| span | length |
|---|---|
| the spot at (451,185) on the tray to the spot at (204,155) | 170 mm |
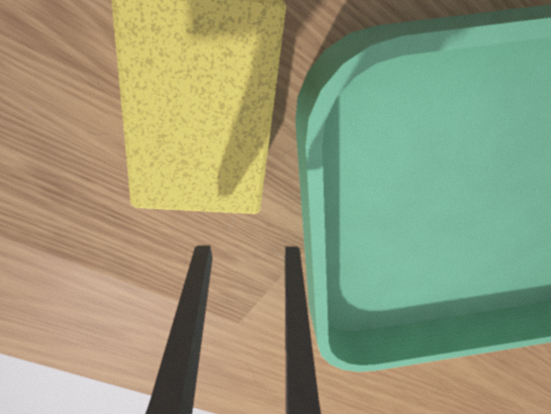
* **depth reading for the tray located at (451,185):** 246 mm
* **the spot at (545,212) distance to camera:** 267 mm
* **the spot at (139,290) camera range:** 274 mm
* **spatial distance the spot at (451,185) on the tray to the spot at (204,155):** 170 mm
